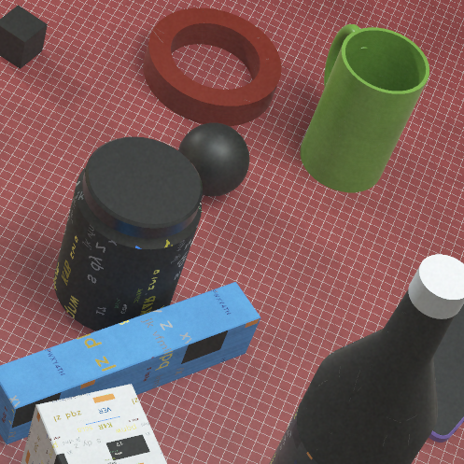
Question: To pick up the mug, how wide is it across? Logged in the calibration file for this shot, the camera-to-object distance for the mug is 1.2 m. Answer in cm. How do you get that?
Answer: Distance = 120.0 cm (given)
Opposite edges: (323, 91), (402, 129)
Size in the image = √((402 − 323)² + (129 − 91)²) = 88 px
Focal length ≈ 1530 px
Physical size = distance × size in the image ÷ focal length = 120.0 × 88 ÷ 1530 = 6.9 cm
